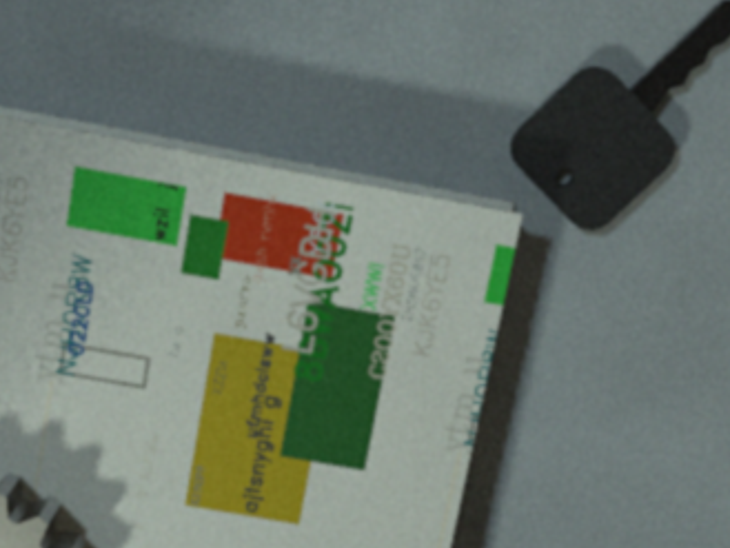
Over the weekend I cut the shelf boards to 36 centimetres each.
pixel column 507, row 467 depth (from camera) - 26.1 centimetres
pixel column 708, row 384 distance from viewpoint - 25.6 centimetres
